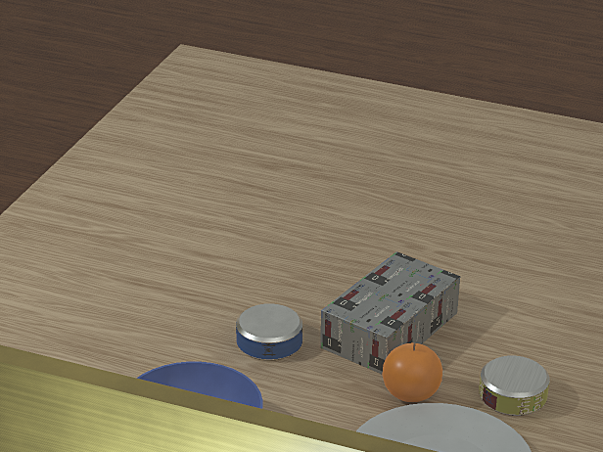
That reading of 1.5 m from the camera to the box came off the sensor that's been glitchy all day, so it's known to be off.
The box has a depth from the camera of 1.9 m.
